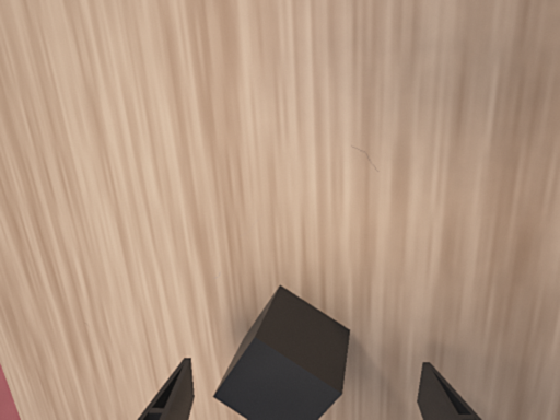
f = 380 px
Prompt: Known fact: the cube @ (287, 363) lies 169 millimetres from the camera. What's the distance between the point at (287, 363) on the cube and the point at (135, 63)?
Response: 162 millimetres

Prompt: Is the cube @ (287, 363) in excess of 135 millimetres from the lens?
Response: yes

